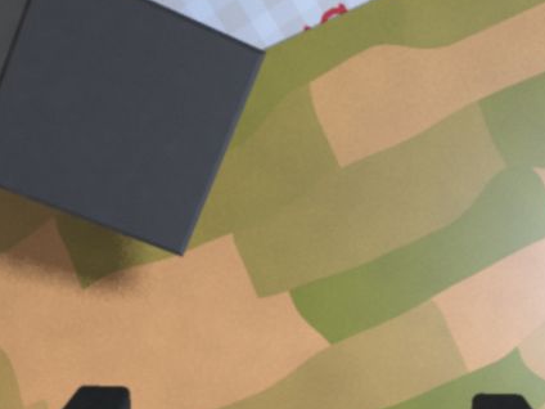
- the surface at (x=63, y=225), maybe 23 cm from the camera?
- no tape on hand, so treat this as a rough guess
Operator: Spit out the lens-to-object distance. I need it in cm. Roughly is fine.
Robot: 17
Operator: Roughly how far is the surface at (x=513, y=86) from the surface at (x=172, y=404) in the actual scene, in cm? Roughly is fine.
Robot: 11
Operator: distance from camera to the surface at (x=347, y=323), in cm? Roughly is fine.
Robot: 18
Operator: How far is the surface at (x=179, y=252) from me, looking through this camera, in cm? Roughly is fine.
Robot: 13
